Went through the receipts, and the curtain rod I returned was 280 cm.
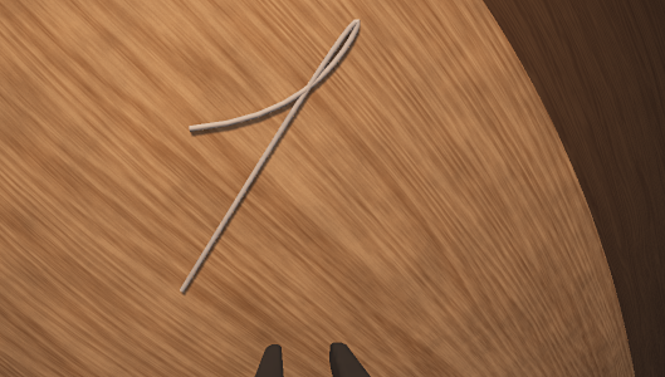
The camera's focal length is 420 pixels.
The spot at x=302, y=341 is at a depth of 38 cm.
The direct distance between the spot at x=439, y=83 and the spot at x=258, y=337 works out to 28 cm.
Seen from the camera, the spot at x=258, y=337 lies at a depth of 37 cm.
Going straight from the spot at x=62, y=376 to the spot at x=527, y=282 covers 51 cm.
